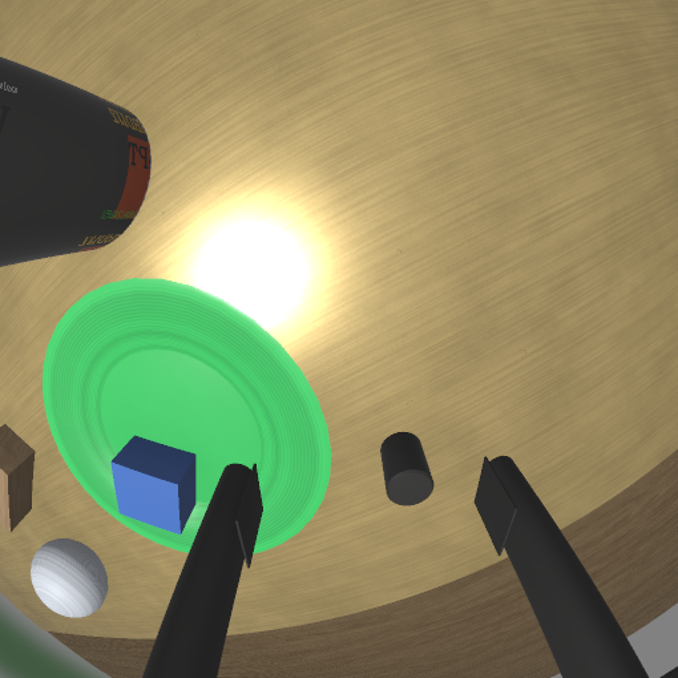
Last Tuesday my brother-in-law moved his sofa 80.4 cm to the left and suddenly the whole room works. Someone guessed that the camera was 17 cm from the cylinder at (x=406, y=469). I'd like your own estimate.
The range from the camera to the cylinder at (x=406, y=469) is 14.8 cm.
